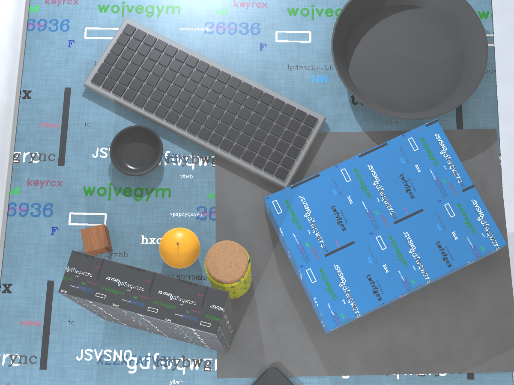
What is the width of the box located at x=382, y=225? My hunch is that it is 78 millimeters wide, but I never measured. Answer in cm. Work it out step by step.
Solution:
Depth ≈ 117.7 cm
Edge pixels: (293, 266), (471, 181)
Size in the image = √((471 − 293)² + (266 − 181)²) = 197 px
Focal length ≈ 820 px
Real size = depth × size in the image / focal length = 117.7 × 197 / 820 = 28.3 cm
